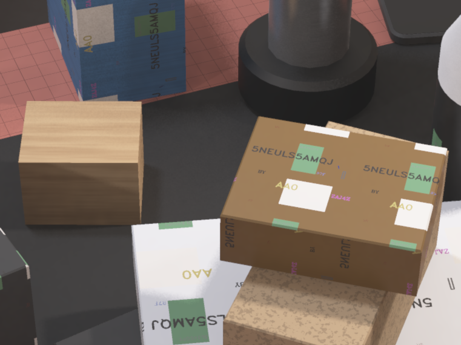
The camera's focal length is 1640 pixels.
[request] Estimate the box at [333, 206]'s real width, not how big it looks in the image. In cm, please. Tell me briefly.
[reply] 9 centimetres
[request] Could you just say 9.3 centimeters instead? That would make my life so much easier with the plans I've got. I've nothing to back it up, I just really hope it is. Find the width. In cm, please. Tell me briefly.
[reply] Approximately 9 centimetres.
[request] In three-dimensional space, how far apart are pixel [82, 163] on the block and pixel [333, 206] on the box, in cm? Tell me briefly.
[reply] ~21.9 centimetres
